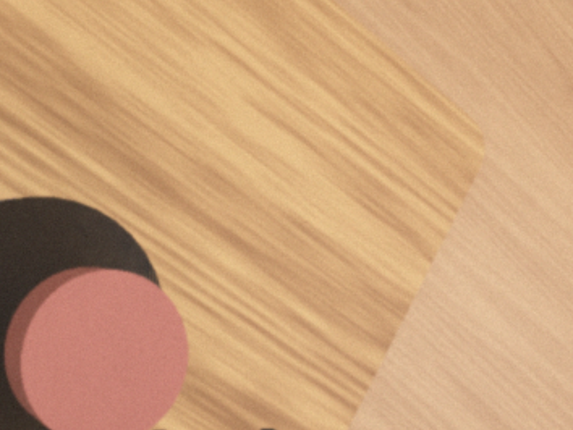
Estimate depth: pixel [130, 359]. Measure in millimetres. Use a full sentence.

The distance from the camera to pixel [130, 359] is 166 mm.

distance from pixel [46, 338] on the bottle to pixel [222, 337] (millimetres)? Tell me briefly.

Straight-line distance, pixel [46, 338] on the bottle to pixel [222, 337]: 187 mm.

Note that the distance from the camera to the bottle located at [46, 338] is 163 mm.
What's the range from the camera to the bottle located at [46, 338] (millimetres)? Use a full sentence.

The range from the camera to the bottle located at [46, 338] is 163 mm.

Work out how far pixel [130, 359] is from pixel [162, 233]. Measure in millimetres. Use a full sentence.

As the crow flies, pixel [130, 359] to pixel [162, 233] is 174 mm.

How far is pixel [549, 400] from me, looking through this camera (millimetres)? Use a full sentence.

The z-distance from the camera to pixel [549, 400] is 429 mm.

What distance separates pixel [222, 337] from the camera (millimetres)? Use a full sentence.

The distance from the camera to pixel [222, 337] is 353 mm.

